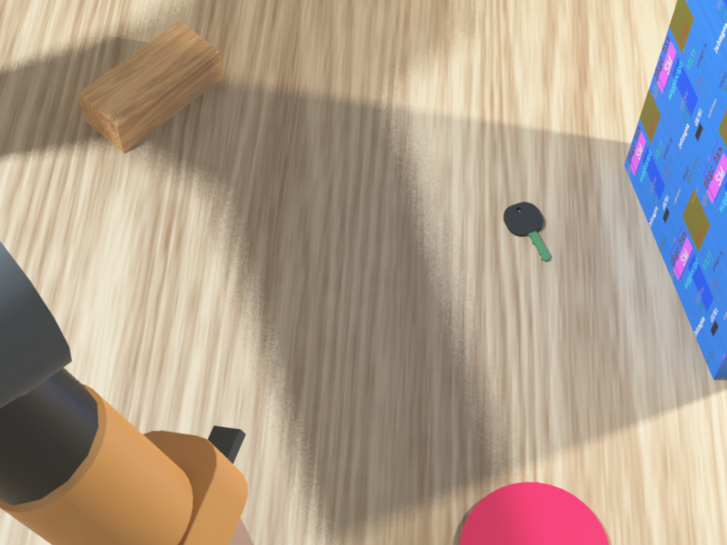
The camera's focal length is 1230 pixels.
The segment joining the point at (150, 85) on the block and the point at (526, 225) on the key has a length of 12.1 inches.
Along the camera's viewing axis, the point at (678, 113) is 32.9 inches out.
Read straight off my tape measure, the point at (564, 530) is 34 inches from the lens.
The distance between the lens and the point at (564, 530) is 34 inches.
